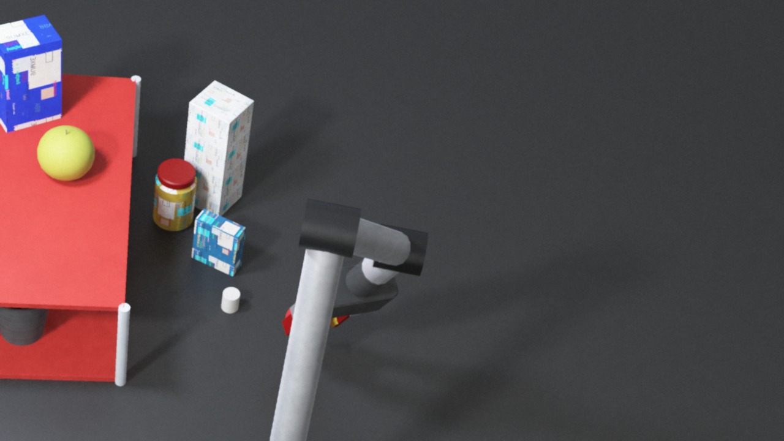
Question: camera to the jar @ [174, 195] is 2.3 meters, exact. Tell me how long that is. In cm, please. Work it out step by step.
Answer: Distance = 230.0 cm (given)
Opposite edges: (172, 230), (177, 158)
Size in the image = sqrt((177 - 172)**2 + (230 - 158)**2) = 72 px
Focal length ~ 1400 px
True size = distance * size in the image / focal length = 230.0 * 72 / 1400 = 11.8 cm
